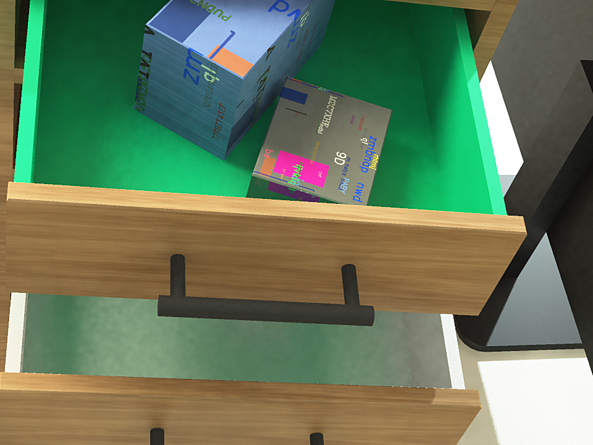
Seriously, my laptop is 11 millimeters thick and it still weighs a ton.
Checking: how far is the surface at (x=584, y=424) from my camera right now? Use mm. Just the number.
1175

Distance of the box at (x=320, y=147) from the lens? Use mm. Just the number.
718

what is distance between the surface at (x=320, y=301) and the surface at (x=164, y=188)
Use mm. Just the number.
117

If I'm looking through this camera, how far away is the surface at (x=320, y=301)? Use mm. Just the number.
678

